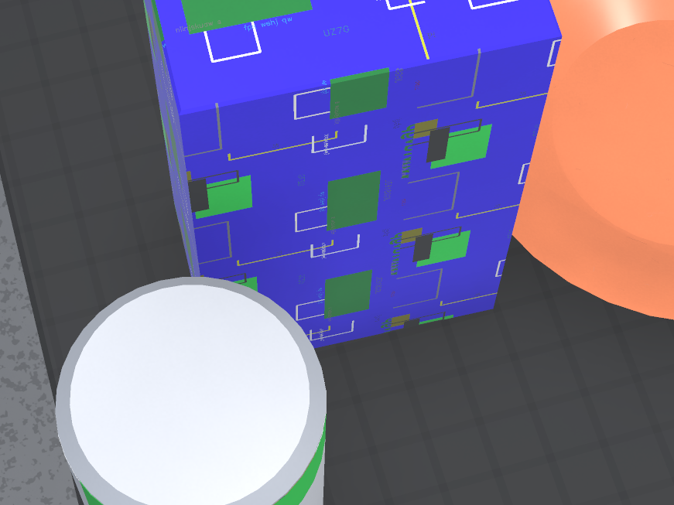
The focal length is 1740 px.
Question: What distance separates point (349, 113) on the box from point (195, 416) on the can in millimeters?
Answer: 82 mm

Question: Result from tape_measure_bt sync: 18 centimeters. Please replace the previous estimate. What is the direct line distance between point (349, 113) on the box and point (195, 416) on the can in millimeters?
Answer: 180 mm

